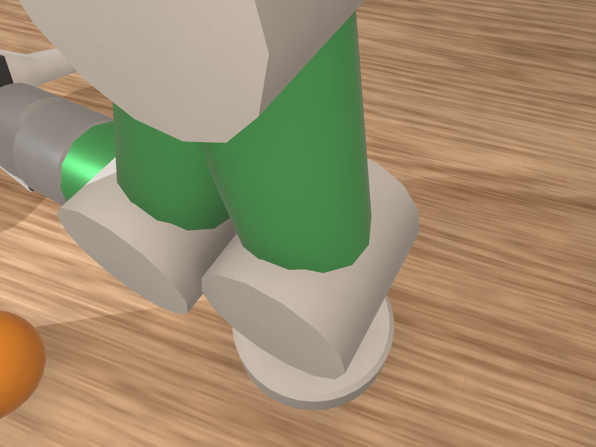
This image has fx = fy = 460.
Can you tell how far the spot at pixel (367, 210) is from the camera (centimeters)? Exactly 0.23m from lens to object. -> 23 cm
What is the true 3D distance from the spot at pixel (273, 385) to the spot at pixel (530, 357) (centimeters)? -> 20.8 cm
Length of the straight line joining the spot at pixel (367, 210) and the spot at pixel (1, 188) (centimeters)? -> 42 cm
